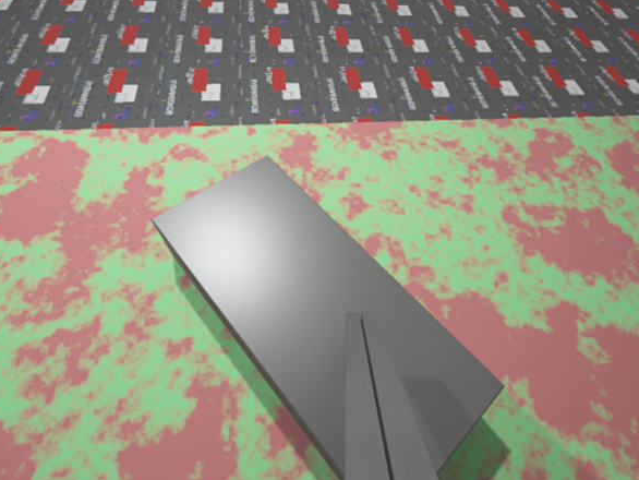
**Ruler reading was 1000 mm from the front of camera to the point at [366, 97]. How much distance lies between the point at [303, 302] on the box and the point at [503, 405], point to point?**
It comes to 86 mm.

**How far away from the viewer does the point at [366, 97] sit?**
According to the information above, 1000 mm.

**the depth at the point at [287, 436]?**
Depth: 122 mm.

